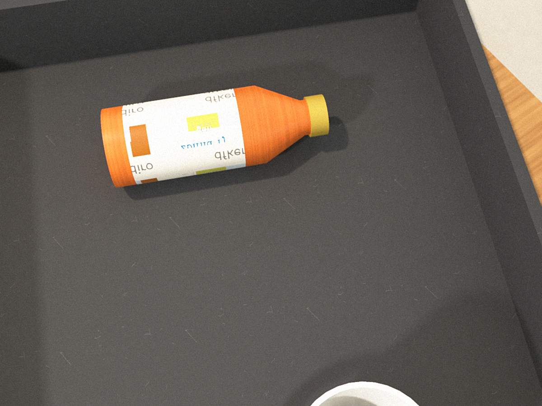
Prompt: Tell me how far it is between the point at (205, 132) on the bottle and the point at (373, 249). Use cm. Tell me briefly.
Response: About 14.7 centimeters apart.

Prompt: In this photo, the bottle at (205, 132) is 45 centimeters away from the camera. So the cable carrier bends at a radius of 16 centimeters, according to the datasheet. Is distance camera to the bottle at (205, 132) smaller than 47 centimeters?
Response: Yes

